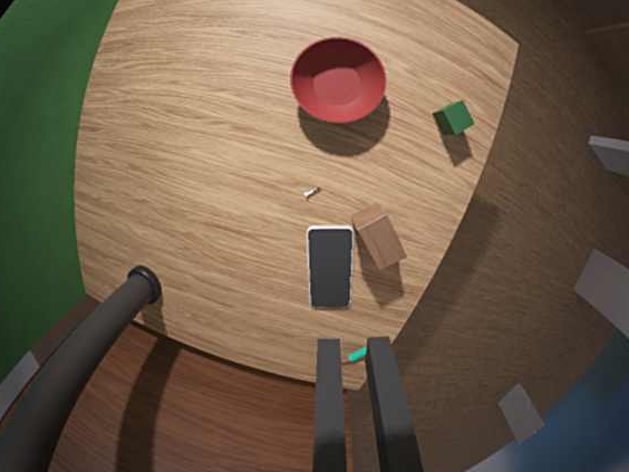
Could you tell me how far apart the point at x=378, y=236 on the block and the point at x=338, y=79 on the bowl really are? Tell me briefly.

Approximately 23.8 centimeters.

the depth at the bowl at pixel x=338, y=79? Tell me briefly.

Looks like 31.8 centimeters.

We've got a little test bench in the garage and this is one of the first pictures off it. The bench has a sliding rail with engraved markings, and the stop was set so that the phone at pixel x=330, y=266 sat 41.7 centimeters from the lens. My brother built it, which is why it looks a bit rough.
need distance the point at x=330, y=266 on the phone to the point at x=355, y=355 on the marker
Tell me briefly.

It comes to 22.2 centimeters.

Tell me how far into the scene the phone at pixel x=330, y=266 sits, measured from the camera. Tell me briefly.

41.7 centimeters, as you mentioned.

